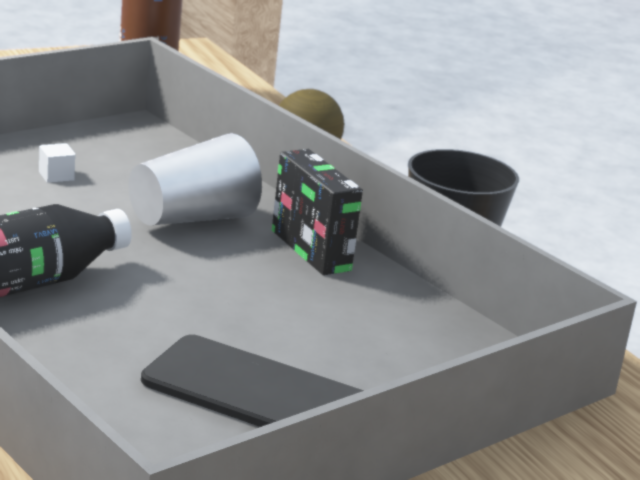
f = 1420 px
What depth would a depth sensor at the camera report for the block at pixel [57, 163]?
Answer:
47.8 inches
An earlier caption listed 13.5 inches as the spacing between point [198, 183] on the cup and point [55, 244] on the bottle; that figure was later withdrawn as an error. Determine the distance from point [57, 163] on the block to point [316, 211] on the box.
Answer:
9.7 inches
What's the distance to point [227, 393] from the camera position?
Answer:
36.6 inches
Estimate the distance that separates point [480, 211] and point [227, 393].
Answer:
11.5 inches
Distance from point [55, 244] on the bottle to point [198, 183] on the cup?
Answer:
6 inches
